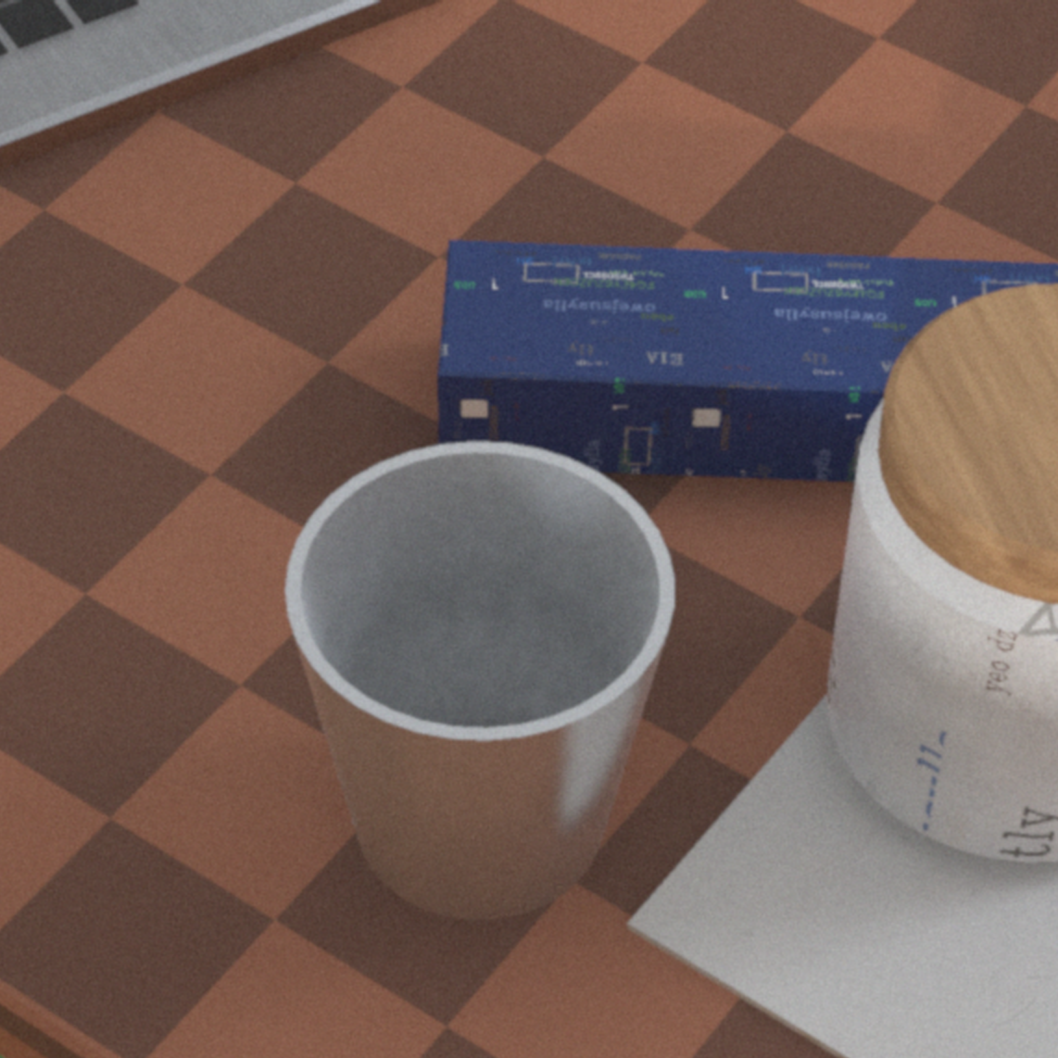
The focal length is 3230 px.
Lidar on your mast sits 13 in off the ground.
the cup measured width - 3 in.
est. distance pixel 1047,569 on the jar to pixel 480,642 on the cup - 5 in.
